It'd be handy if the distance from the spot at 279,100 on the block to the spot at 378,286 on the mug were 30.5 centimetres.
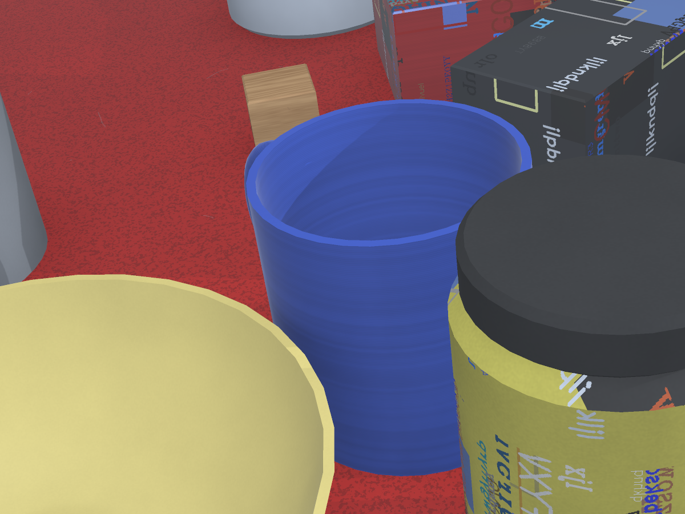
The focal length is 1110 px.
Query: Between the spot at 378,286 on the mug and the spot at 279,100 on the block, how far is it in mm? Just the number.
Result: 231
